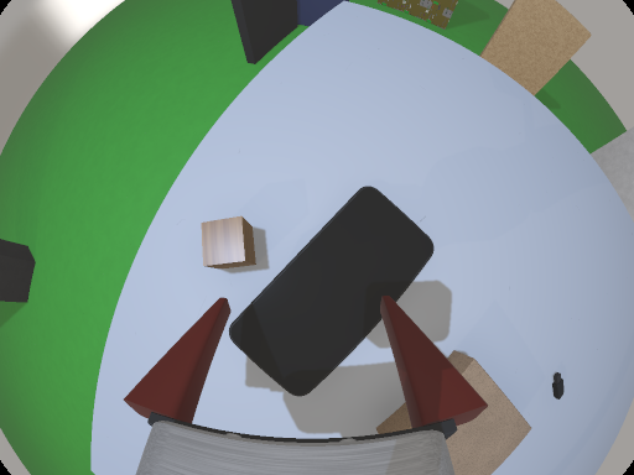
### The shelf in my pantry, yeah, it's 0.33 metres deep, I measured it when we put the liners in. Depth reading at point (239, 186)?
0.182 metres

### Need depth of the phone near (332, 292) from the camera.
0.159 metres

